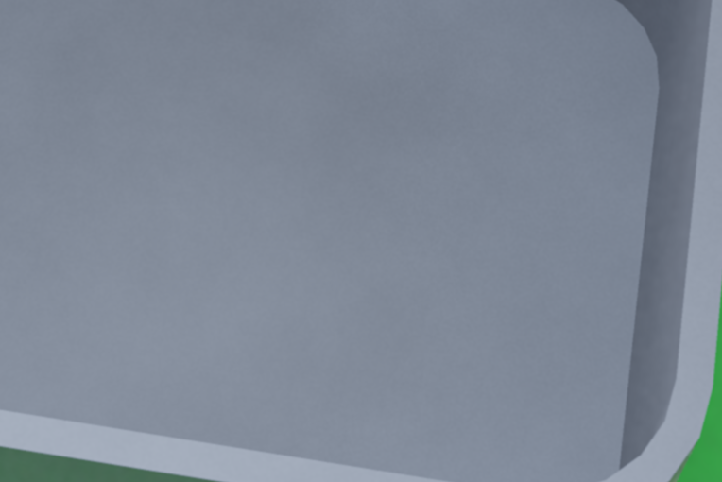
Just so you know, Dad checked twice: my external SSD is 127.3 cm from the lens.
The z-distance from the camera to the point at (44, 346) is 44.3 cm.
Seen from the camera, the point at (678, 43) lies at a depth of 44.7 cm.
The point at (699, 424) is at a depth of 36.4 cm.
